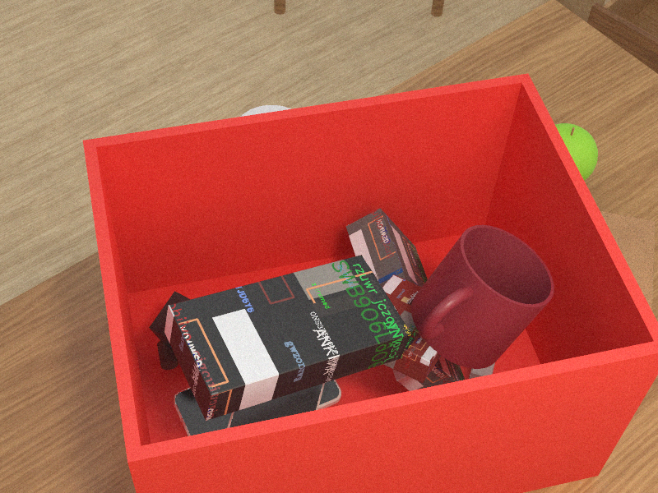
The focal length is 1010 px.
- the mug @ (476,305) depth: 79.8 cm
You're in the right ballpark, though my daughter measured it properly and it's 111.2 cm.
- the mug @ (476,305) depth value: 111.2 cm
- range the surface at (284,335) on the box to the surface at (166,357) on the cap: 31.2 cm
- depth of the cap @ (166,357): 133.6 cm
